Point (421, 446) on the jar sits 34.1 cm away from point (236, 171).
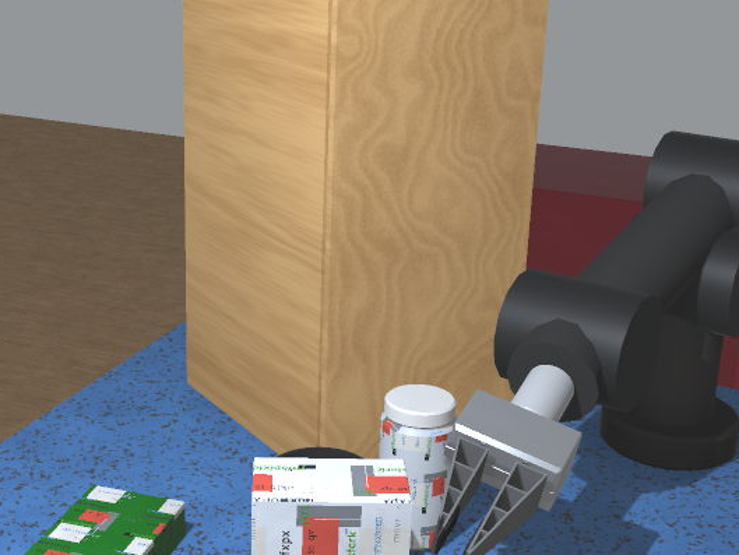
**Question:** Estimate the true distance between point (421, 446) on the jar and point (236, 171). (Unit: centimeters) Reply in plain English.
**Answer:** I get 34.1cm.

